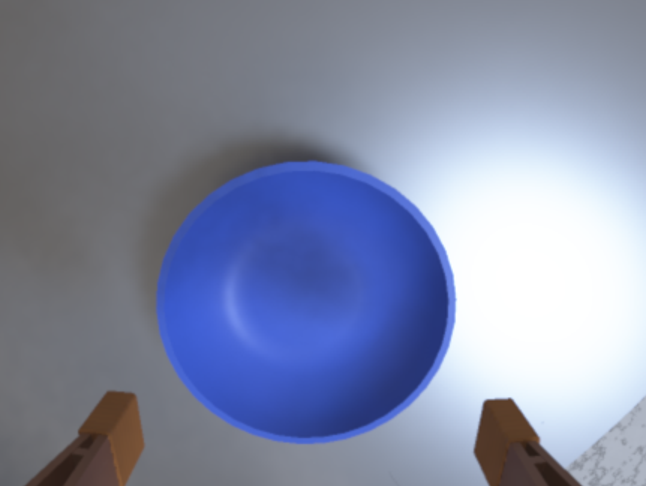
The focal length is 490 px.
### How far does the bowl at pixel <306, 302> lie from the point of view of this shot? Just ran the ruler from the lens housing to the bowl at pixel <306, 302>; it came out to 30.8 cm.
That's 30.8 cm.

